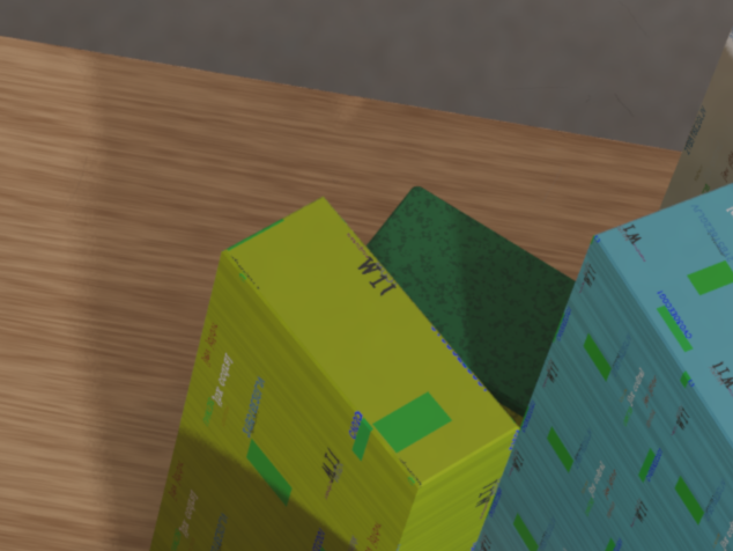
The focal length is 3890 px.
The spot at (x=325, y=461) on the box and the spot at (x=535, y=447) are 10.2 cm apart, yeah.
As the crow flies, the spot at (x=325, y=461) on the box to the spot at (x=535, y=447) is 10.2 cm.
